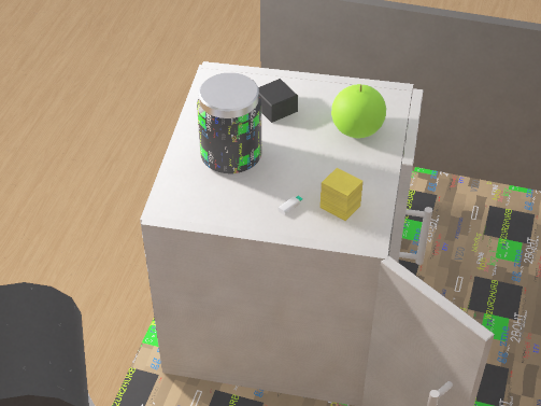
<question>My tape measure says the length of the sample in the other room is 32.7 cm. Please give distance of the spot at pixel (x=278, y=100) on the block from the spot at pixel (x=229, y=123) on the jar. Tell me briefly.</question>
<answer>Roughly 13.9 cm in a straight line.</answer>
